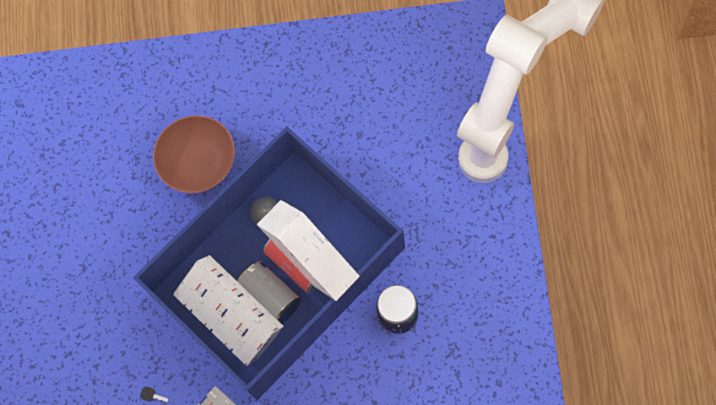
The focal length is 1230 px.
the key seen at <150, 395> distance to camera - 2.29m
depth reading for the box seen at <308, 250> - 2.14m
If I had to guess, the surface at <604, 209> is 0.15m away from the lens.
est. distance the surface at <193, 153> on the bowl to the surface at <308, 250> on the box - 0.41m
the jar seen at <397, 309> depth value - 2.21m
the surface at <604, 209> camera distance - 3.18m
